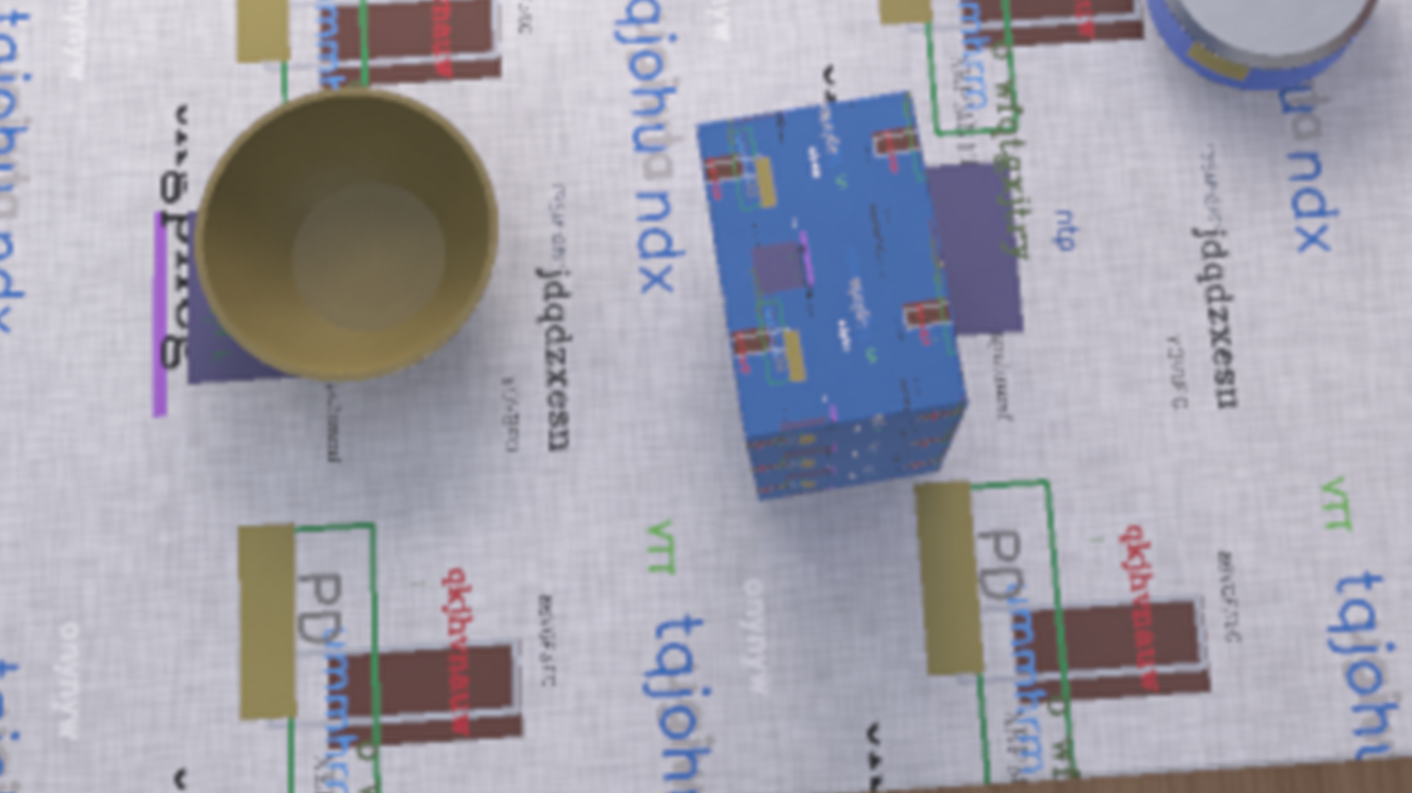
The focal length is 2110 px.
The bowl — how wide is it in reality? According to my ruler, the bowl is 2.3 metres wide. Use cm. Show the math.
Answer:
2.3 metres can't be right, so I'll go by the picture.
Depth ≈ 76.2 cm
Edges: (195, 234), (496, 234)
Span in pixels = 496 - 195 = 301 px
True span = depth · span in pixels / focal length = 76.2 · 301 / 2110 = 10.9 cm
